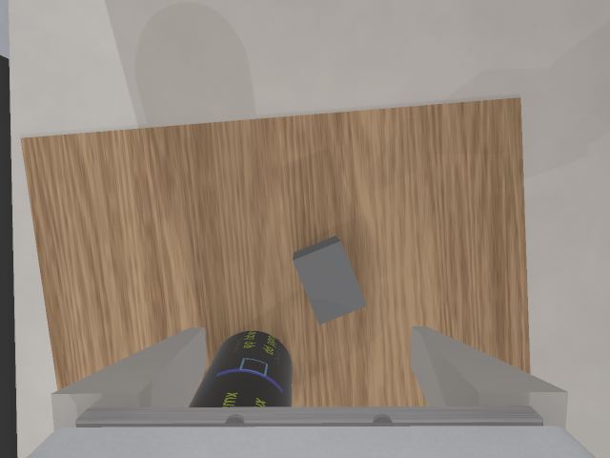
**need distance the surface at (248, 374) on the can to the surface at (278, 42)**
Approximately 24.5 cm

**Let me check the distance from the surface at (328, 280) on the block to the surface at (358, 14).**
Approximately 20.8 cm

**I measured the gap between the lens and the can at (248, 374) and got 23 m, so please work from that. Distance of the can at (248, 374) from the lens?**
I think there's been a mix-up: it looks like 23 cm, not 23 m.

